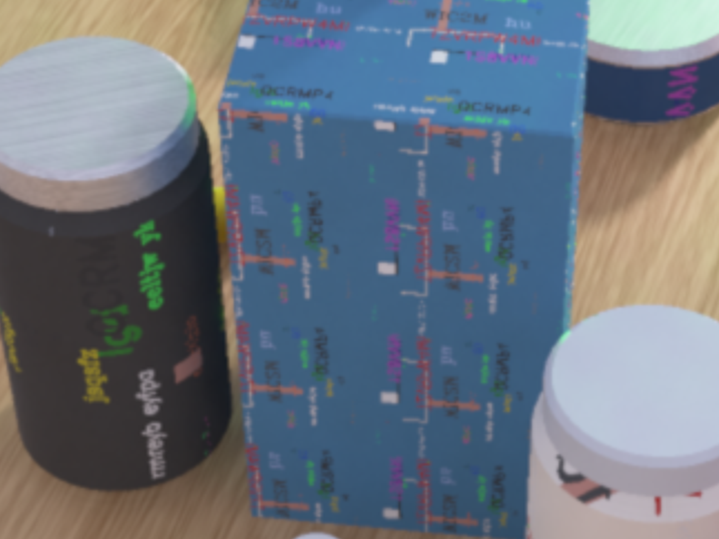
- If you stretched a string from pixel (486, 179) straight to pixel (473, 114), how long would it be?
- 1.8 centimeters
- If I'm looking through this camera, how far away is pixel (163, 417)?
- 68.1 centimeters
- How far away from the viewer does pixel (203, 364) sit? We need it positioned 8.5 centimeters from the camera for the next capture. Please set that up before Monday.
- 68.1 centimeters
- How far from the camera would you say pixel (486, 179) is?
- 58.8 centimeters
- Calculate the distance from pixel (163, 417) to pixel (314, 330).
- 6.9 centimeters
